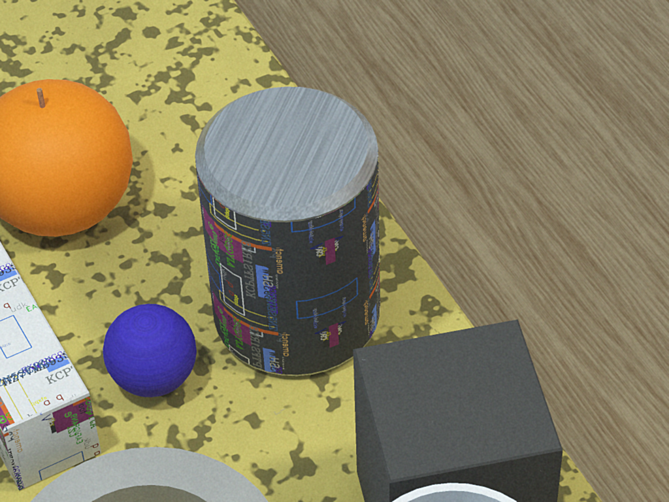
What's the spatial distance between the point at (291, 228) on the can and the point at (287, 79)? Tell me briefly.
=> approx 211mm
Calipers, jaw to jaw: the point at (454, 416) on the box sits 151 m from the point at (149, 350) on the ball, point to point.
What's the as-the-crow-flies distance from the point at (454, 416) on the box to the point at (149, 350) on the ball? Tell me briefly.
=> It looks closer to 151mm, so I'd double-check that 151 m.
